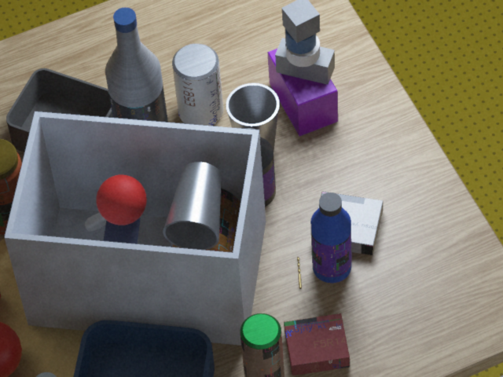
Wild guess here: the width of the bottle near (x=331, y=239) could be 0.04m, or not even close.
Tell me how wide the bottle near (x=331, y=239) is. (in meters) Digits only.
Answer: 0.05
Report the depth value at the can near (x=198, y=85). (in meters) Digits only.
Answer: 2.85
